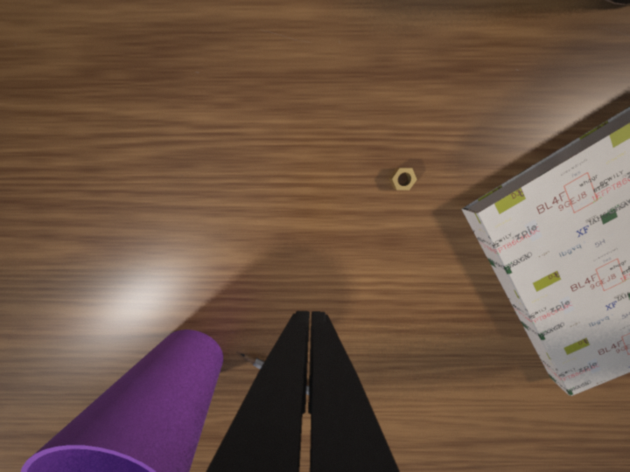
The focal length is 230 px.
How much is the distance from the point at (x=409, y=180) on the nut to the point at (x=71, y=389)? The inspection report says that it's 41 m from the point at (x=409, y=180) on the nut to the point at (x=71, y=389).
About 40.9 centimetres, going by the photo. Is 41 m a typo?
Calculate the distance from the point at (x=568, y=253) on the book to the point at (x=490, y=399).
Straight line: 18 centimetres.
